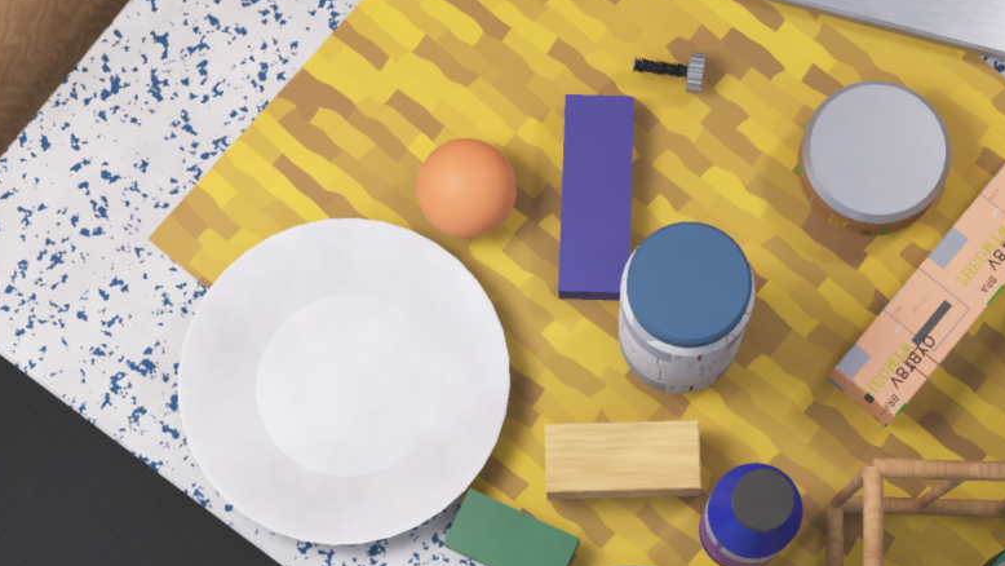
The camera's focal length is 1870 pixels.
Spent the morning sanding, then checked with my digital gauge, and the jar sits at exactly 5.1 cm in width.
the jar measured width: 5.1 cm
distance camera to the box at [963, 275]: 80.7 cm
